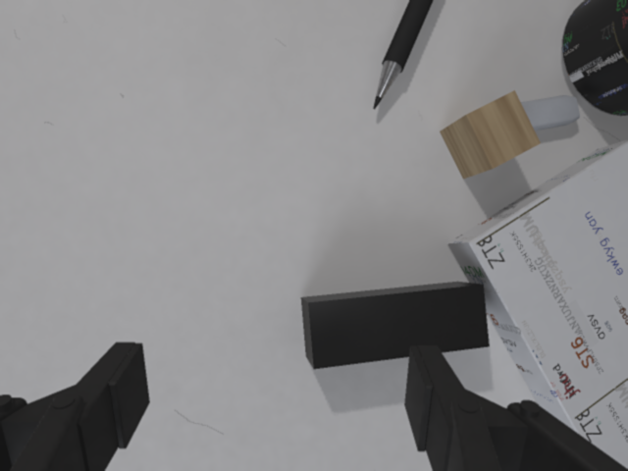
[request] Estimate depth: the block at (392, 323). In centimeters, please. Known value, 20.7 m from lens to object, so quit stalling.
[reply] About 20.7 centimetres, going by the photo. Is 20.7 m a typo?
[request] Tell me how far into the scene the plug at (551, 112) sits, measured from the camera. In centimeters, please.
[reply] I'd say 24.6 centimetres.
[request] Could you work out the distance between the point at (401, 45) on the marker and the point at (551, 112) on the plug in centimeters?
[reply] I get 9.3 centimetres.
